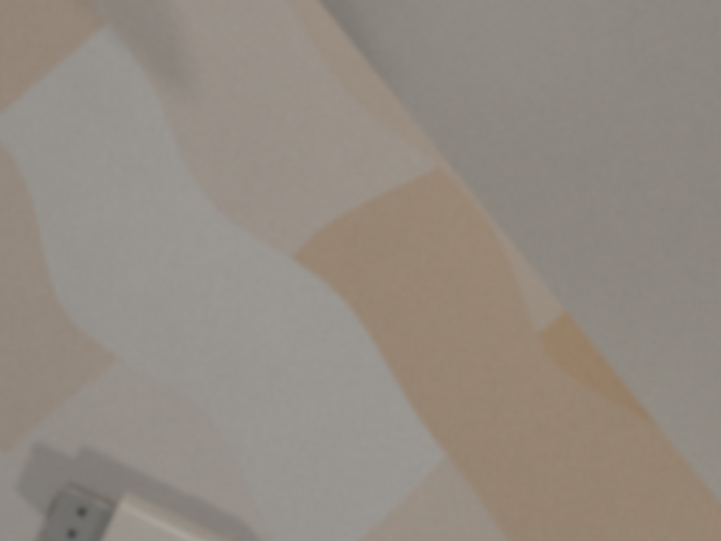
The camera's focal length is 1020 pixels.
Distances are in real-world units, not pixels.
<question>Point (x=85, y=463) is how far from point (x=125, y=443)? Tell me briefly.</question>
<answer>I'd say 1 centimetre.</answer>
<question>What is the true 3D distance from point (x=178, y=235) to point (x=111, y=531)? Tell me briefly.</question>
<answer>Just about 6.3 centimetres.</answer>
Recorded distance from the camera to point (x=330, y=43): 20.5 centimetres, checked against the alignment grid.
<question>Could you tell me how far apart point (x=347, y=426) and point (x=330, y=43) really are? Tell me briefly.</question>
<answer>I get 7.8 centimetres.</answer>
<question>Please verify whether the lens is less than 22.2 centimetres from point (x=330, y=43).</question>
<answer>Yes</answer>
